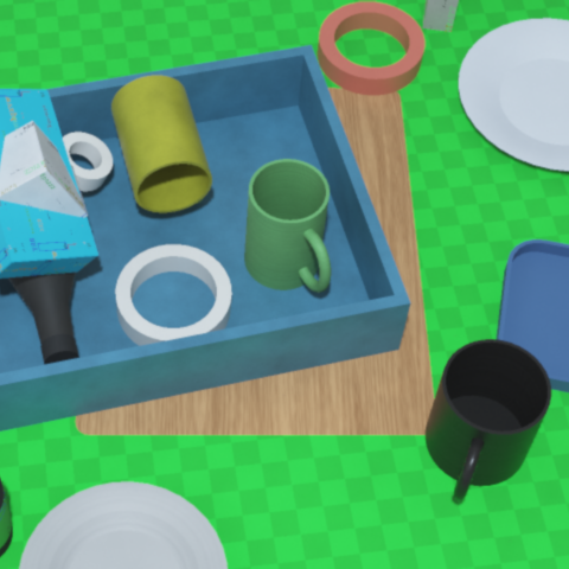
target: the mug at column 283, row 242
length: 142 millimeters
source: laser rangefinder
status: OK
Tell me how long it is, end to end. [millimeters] According to the information above, 142 millimeters.
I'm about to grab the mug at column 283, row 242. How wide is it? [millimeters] 79 millimeters wide.
